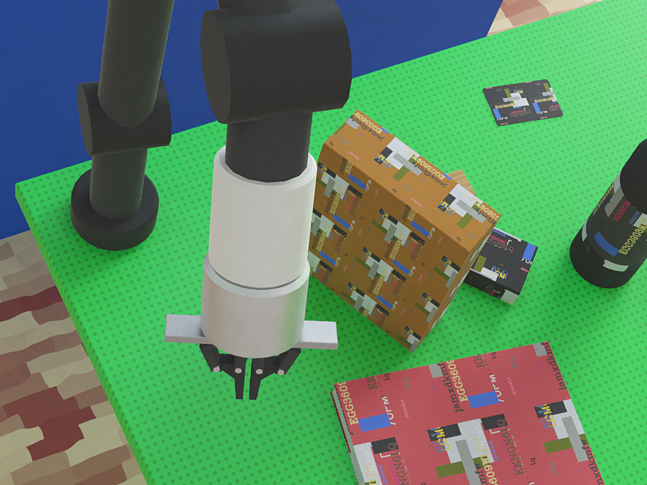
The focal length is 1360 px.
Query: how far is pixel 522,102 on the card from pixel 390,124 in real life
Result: 0.6 feet
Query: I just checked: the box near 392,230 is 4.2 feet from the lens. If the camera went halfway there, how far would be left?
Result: 2.1 feet
